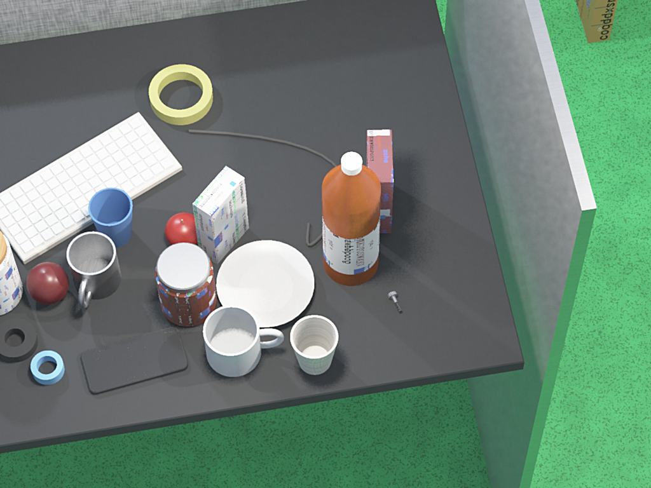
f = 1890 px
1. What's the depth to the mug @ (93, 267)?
It's about 302 cm away.
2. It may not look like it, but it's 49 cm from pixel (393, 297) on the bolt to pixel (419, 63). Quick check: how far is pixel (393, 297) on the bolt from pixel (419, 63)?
49 cm
